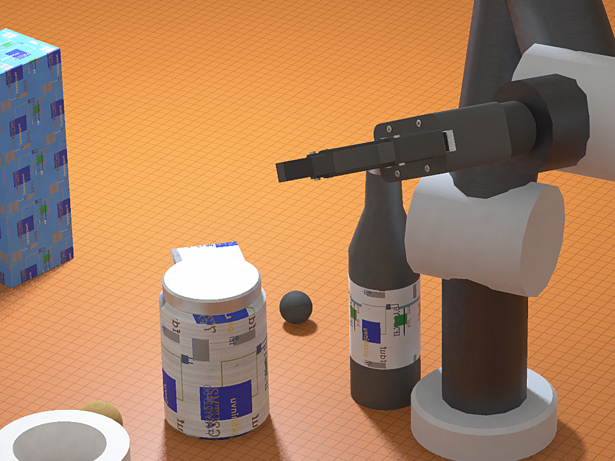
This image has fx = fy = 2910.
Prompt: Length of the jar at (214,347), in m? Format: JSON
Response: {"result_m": 0.15}

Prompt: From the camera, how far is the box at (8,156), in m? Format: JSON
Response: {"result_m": 2.63}

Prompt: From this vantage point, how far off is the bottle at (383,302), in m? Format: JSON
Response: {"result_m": 2.41}

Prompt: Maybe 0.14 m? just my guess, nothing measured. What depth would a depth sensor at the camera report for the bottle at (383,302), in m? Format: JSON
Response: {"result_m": 2.41}

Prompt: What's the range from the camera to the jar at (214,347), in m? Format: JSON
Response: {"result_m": 2.38}

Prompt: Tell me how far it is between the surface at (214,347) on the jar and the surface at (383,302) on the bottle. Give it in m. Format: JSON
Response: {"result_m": 0.15}

